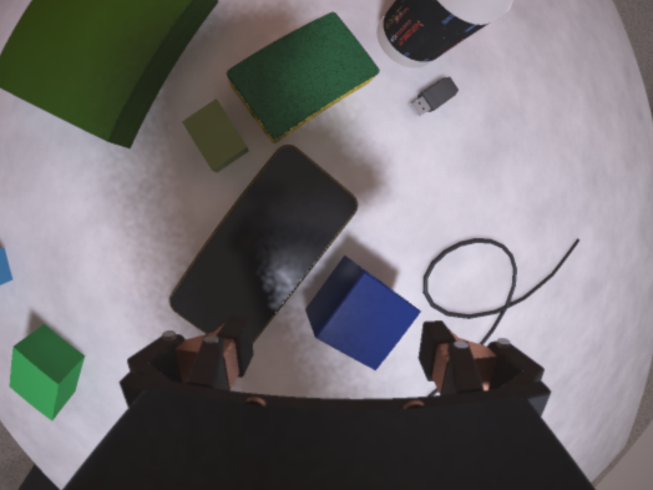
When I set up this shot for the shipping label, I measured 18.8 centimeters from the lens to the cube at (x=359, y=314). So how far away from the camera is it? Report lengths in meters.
0.188m
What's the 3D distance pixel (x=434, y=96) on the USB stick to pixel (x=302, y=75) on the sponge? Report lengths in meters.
0.105m
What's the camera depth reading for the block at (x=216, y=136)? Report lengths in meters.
0.182m
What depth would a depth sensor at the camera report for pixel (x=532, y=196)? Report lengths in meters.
0.26m
